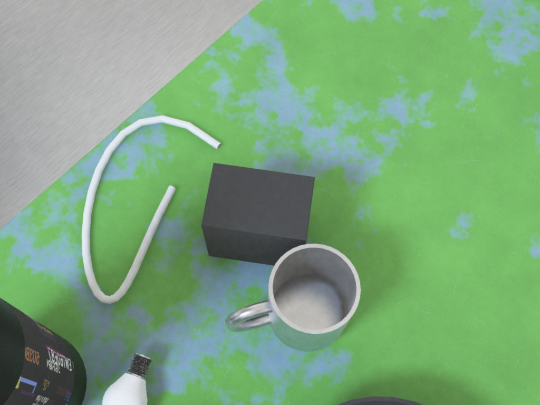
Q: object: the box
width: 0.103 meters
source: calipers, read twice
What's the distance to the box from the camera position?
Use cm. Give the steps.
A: True size = 10.3 cm, as given
Edge pixels: (204, 208), (308, 223)
Apparent size = sqrt((308 - 204)**2 + (223 - 208)**2) = 105 px
Focal length ~ 680 px
Depth = focal length * true size / apparent size = 680 * 10.3 / 105 = 66.7 cm
